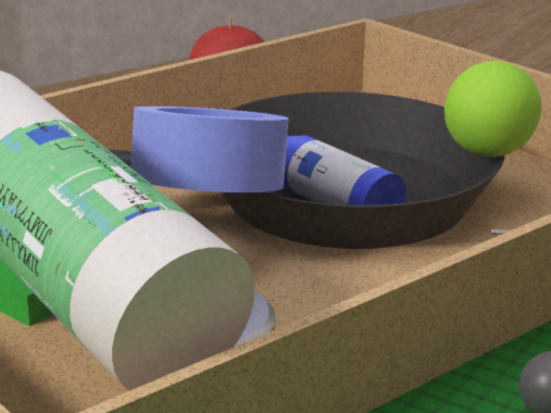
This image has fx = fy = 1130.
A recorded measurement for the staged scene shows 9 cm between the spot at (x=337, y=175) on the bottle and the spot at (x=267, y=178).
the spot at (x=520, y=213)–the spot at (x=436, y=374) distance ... 21.6 cm
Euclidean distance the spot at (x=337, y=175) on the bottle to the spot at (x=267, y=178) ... 9 cm
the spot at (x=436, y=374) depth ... 60.5 cm
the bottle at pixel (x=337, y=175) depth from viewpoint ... 74.7 cm
